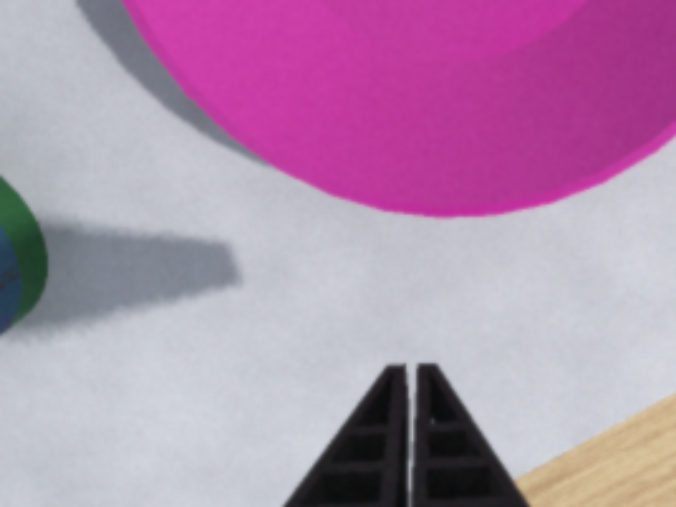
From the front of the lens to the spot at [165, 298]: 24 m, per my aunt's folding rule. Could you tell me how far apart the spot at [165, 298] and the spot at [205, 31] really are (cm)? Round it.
9 cm

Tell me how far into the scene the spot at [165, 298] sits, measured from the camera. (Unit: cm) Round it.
I think there's been a mix-up: it looks like 24 cm, not 24 m.

